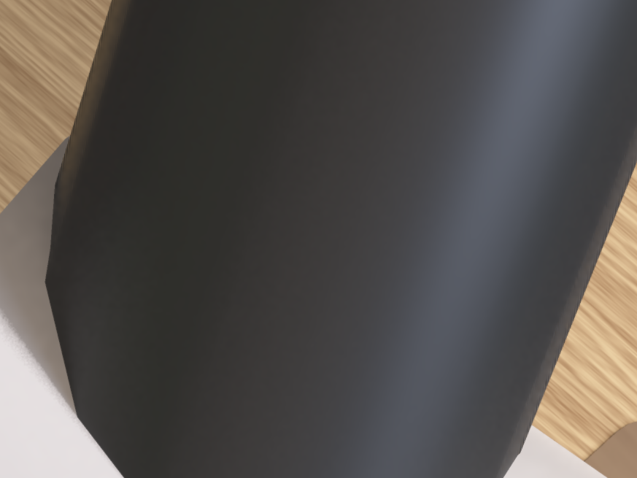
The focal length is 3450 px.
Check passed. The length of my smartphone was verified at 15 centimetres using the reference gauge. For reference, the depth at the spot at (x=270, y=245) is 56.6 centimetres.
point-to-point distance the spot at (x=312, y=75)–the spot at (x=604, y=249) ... 58.7 centimetres
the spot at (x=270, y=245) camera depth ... 56.6 centimetres
